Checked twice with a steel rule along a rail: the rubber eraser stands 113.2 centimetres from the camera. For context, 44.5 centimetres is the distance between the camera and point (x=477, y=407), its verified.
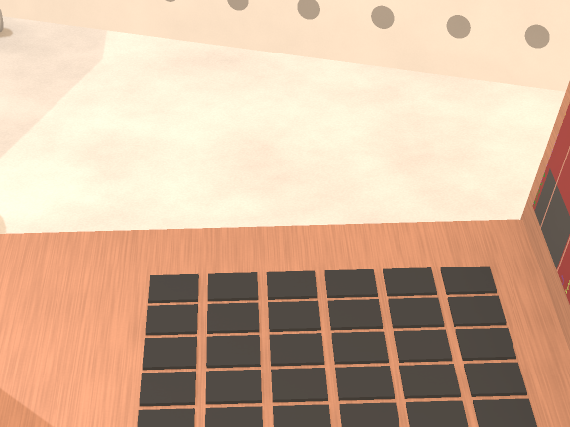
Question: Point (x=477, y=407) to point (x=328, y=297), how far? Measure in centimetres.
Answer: 7.4 centimetres

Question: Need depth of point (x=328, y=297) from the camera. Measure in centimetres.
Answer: 50.1 centimetres

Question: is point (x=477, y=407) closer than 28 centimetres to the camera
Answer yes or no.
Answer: no

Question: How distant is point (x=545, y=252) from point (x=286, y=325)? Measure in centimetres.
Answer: 9.2 centimetres

